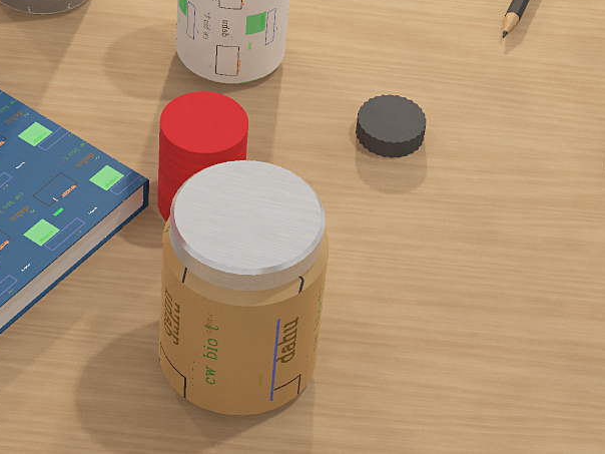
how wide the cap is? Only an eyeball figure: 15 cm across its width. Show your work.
Distance ≈ 110.6 cm
Edge pixels: (356, 121), (424, 130)
Span in pixels = √((424 − 356)² + (130 − 121)²) = 69 px
Focal length ≈ 1960 px
Actual span = distance × span in pixels ÷ focal length = 110.6 × 69 ÷ 1960 = 3.9 cm
